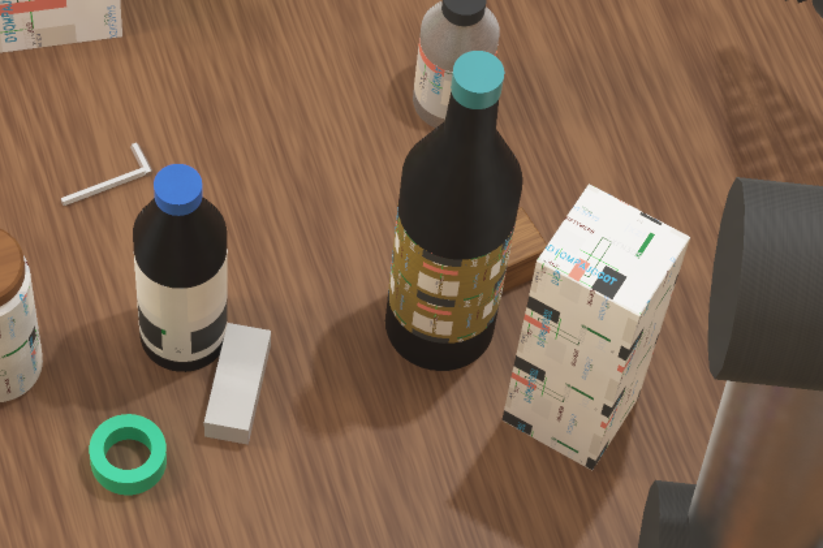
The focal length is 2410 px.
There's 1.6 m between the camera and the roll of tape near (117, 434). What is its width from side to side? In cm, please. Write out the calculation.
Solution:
Depth ≈ 160.0 cm (from the question)
Opposite edges: (90, 454), (166, 454)
Span in the image = 166 - 90 = 76 px
True span = depth * span in the image / focal length = 160.0 * 76 / 2410 = 5.0 cm
